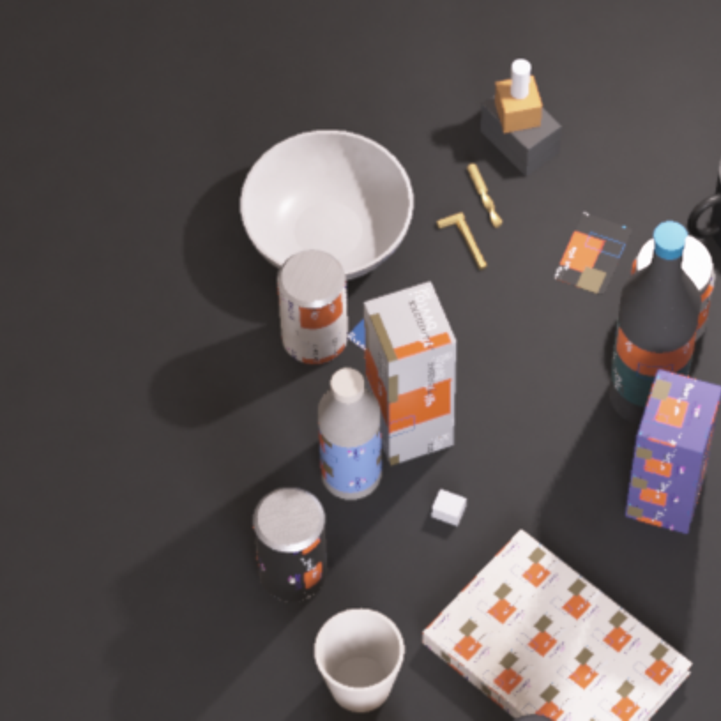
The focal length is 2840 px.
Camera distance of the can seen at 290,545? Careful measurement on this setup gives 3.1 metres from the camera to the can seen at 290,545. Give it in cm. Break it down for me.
Depth ≈ 310.0 cm (given)
Answer: 310.0 cm
